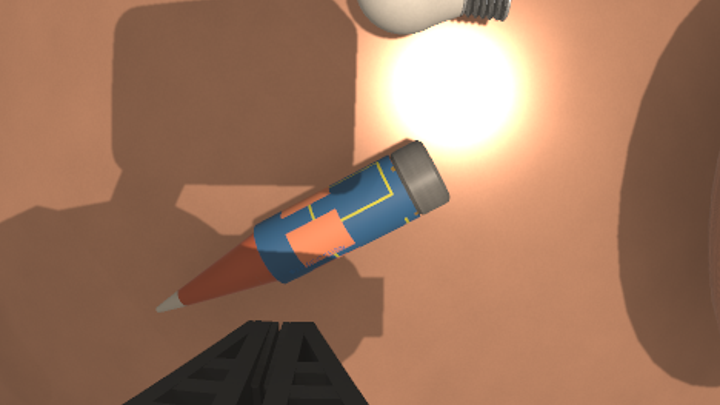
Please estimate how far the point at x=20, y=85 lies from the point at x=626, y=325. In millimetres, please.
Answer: Straight-line distance, the point at x=20, y=85 to the point at x=626, y=325: 224mm.
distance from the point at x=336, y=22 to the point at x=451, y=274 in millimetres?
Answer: Taking depth into account, the point at x=336, y=22 and the point at x=451, y=274 are 80mm apart.
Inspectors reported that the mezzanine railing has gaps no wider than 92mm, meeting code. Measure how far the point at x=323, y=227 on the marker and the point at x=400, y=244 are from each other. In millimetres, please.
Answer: From the point at x=323, y=227 on the marker to the point at x=400, y=244 it is 29mm.
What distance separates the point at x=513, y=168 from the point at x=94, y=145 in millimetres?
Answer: In the real scene, the point at x=513, y=168 and the point at x=94, y=145 are separated by 128mm, point to point.
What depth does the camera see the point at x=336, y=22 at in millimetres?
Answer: The camera is separated from the point at x=336, y=22 by 123mm.
